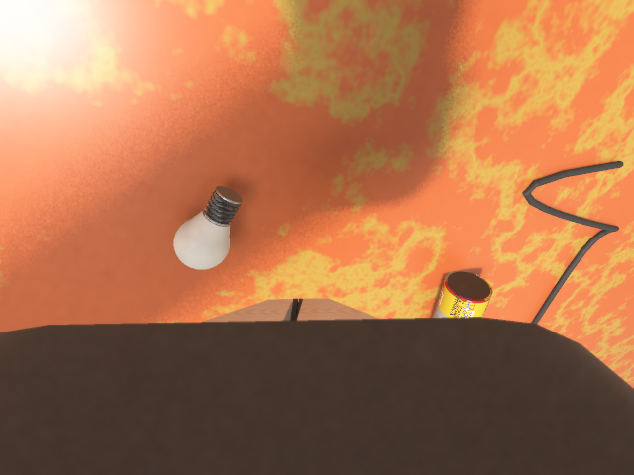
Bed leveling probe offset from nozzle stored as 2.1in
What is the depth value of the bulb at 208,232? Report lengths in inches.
6.1in.
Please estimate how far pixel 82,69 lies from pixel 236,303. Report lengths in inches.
5.6in.
